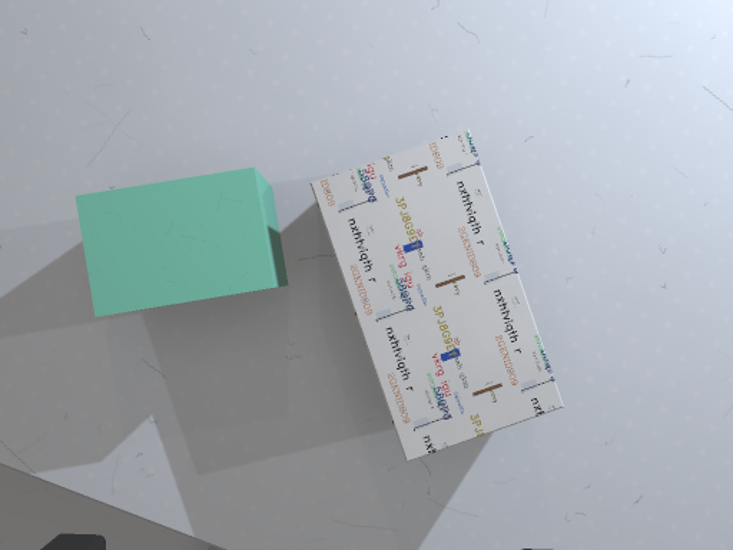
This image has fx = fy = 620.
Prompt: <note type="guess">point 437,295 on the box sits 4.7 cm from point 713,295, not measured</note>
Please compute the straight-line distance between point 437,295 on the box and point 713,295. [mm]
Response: 174 millimeters

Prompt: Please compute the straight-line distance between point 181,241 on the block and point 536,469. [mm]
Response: 223 millimeters

